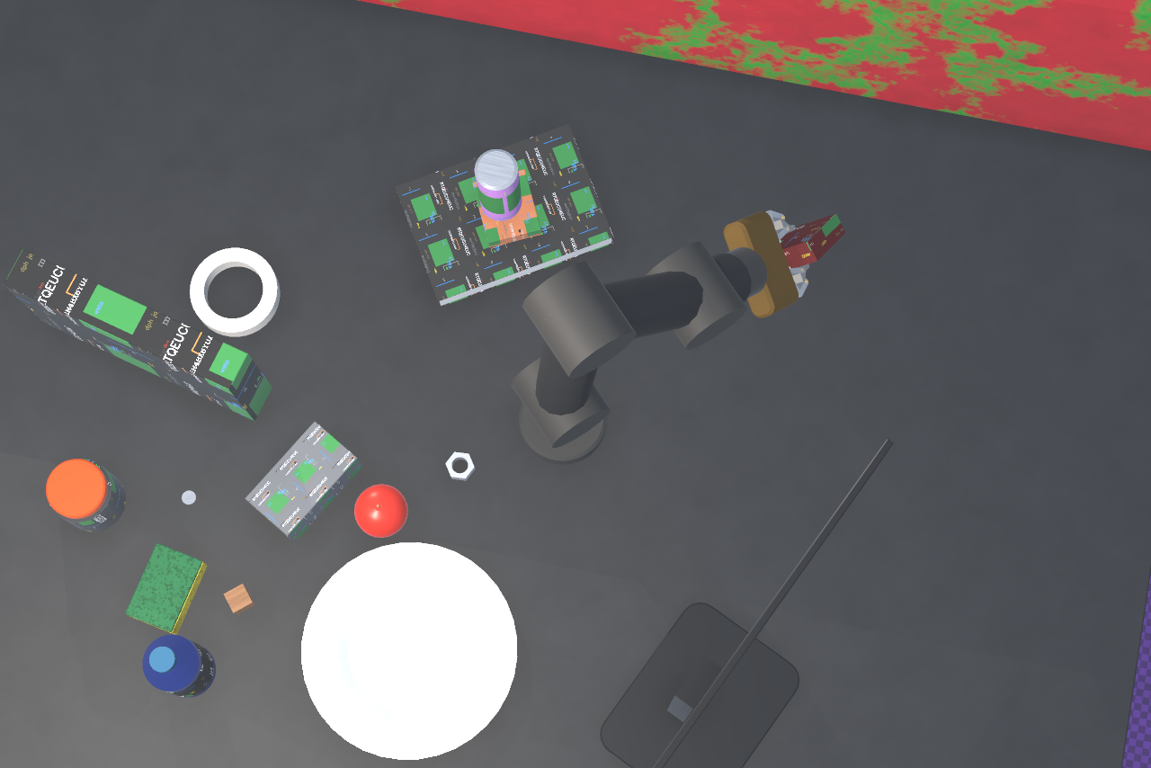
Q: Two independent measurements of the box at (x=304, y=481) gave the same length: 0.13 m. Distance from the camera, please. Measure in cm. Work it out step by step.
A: Actual size = 13.0 cm (given)
Edge pixels: (270, 520), (339, 442)
Size in the image = √((339 - 270)² + (520 - 442)²) = 104 px
Focal length ≈ 2050 px
Distance from the camera = focal length × actual size / size in the image = 2050 × 13.0 / 104 = 256.2 cm
